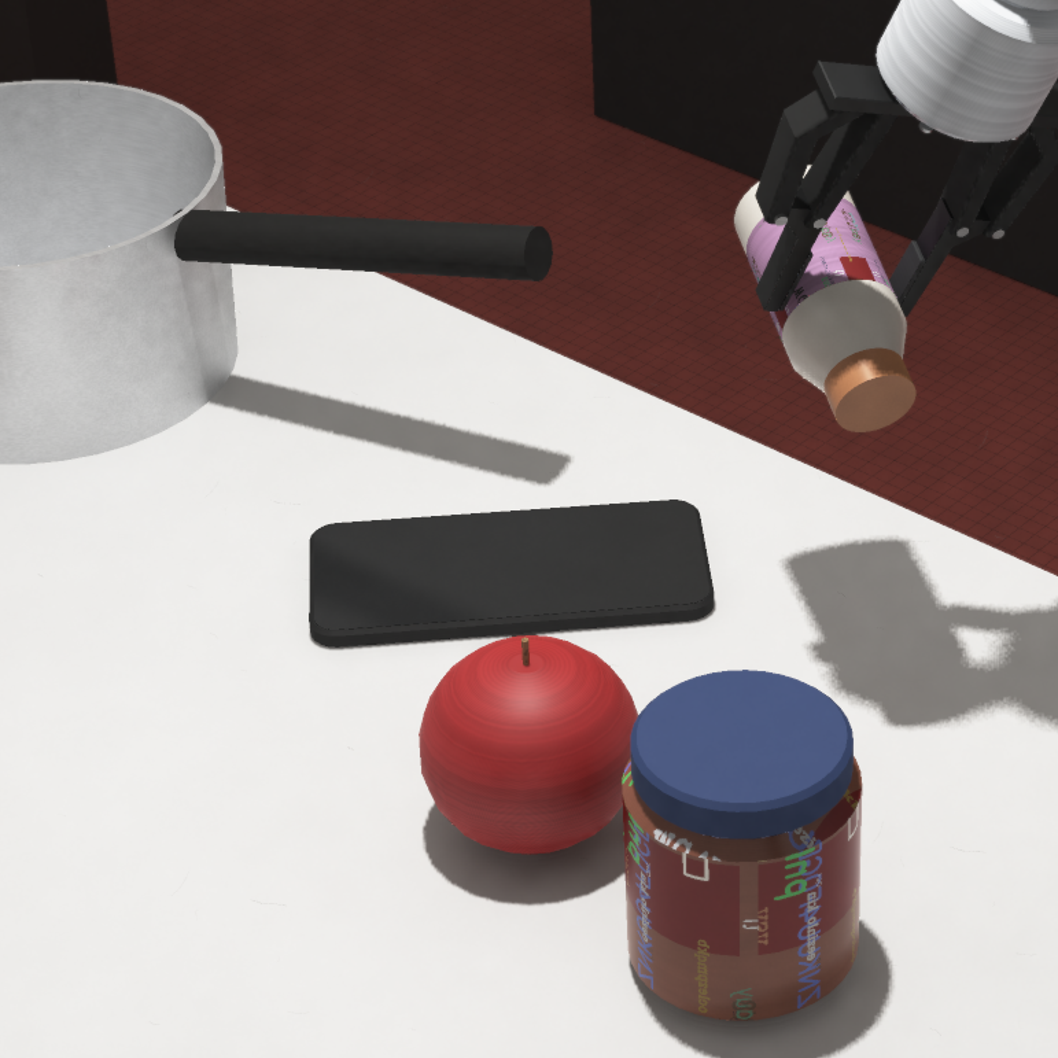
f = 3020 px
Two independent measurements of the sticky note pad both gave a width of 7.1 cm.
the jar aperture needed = 7.6 cm.
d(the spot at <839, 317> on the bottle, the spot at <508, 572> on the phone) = 21.1 cm.
